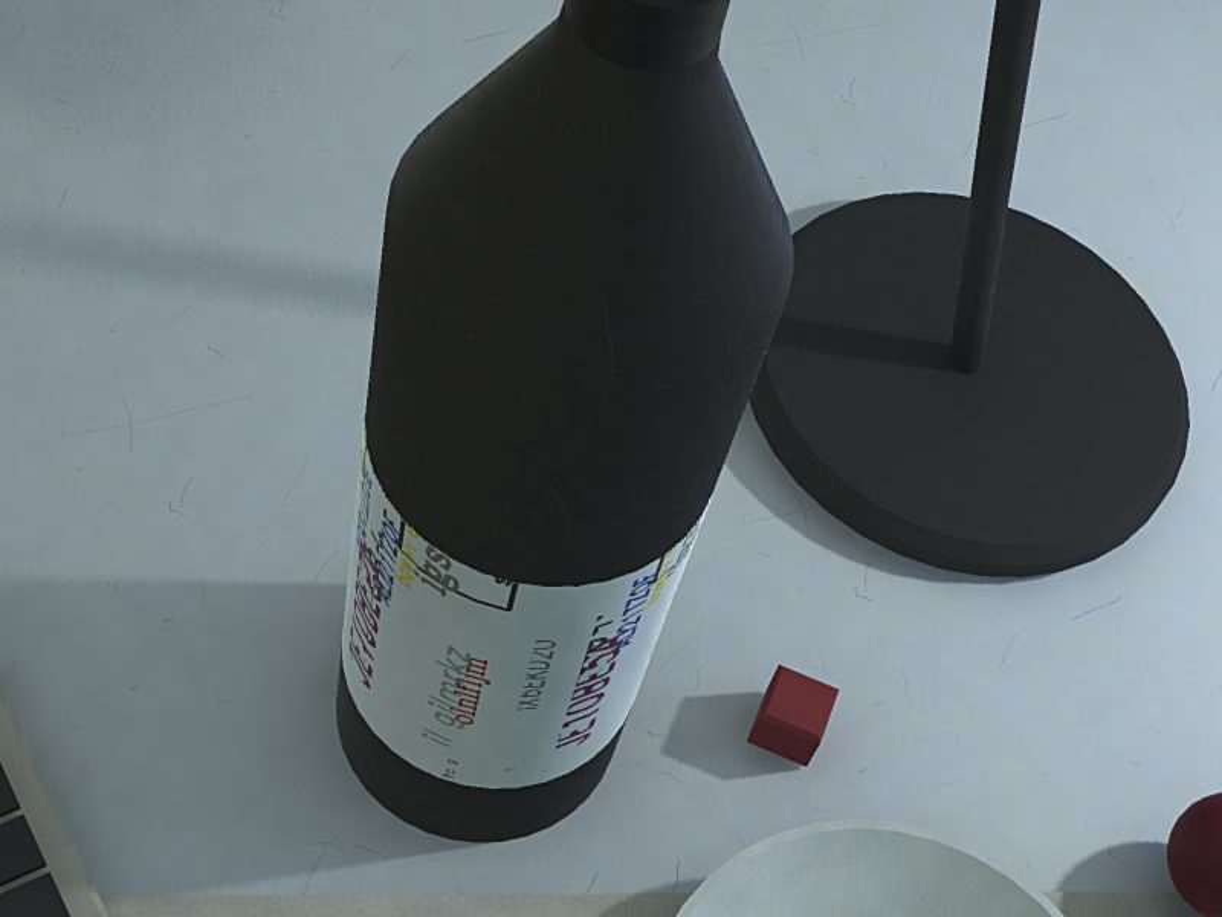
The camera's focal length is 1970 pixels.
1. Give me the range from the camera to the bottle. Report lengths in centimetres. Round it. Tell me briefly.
40cm or so.
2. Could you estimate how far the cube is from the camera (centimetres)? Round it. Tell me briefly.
60cm, roughly.
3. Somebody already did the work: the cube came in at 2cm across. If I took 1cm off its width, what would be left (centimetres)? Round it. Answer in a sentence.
That would be 1cm.
